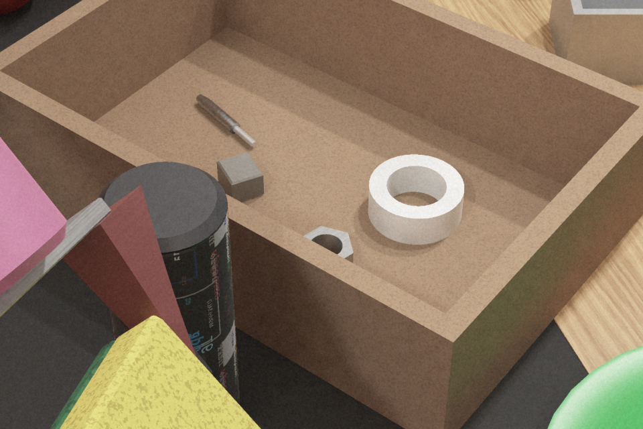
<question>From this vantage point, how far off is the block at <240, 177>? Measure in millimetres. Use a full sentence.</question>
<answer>Measured from the camera, the block at <240, 177> is 701mm away.</answer>
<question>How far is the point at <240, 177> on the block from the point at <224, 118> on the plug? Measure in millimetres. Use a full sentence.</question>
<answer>A straight line from the point at <240, 177> on the block to the point at <224, 118> on the plug would be 62mm long.</answer>
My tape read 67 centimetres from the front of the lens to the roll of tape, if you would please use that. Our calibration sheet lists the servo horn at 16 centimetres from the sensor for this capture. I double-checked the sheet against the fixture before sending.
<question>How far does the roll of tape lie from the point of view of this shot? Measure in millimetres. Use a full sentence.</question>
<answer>Relative to the camera, the roll of tape sits at a depth of 670mm.</answer>
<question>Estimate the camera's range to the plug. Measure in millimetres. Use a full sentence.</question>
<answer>Seen from the camera, the plug lies at a depth of 747mm.</answer>
